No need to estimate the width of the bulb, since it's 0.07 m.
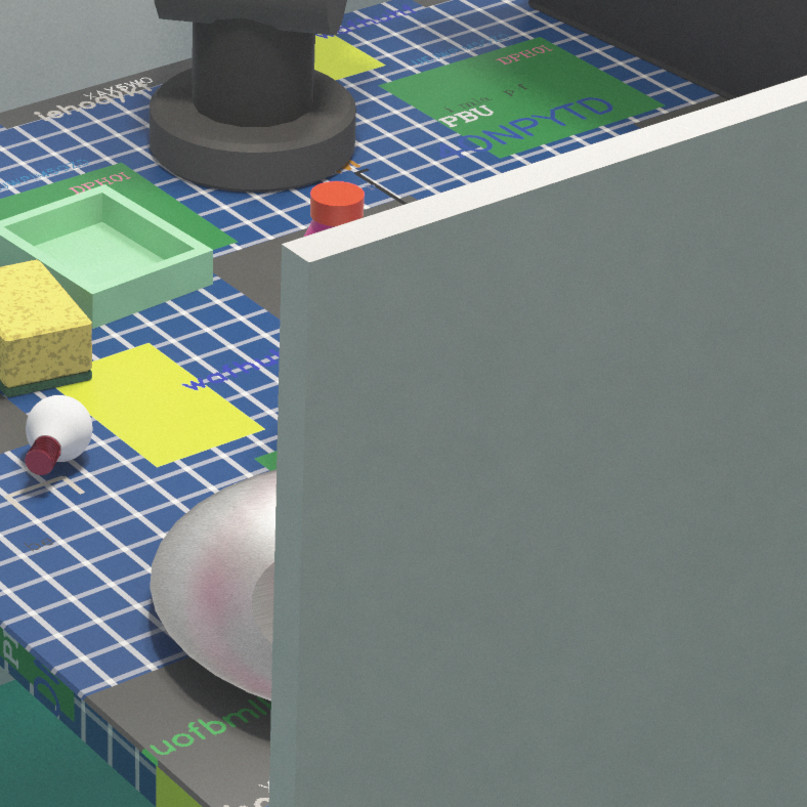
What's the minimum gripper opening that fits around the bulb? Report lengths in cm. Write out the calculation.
Physical size: about 7.0 cm, as given
Answer: 7.0 cm
